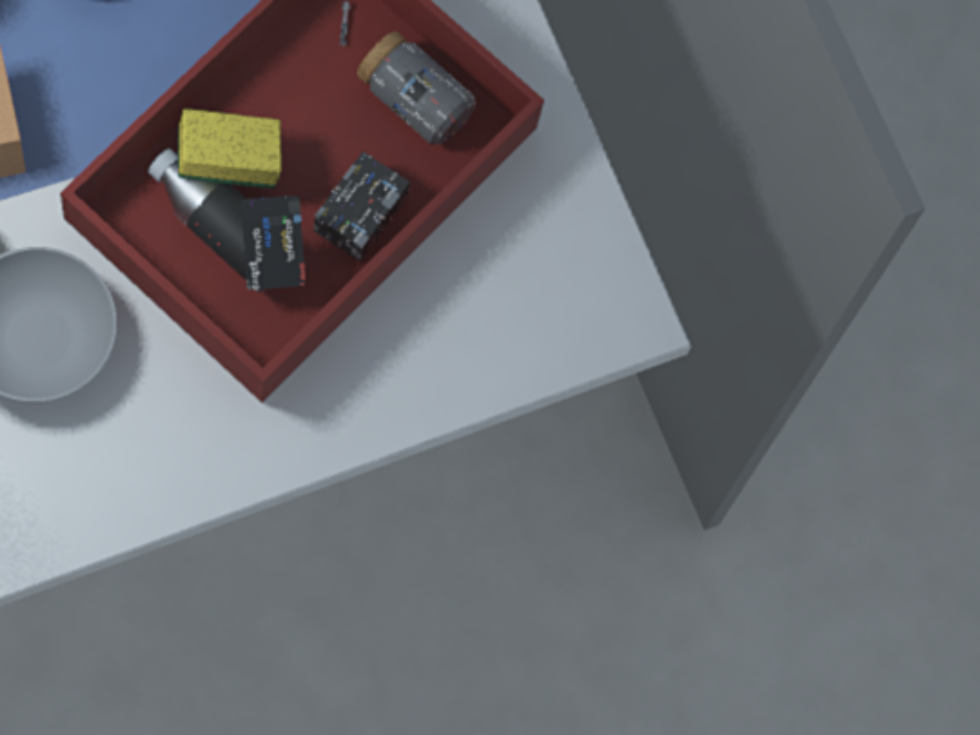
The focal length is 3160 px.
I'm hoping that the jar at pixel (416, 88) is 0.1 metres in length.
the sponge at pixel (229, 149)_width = 0.06 metres.
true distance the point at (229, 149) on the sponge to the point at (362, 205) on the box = 0.13 metres.
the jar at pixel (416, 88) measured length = 0.11 metres.
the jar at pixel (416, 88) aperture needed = 0.06 metres.
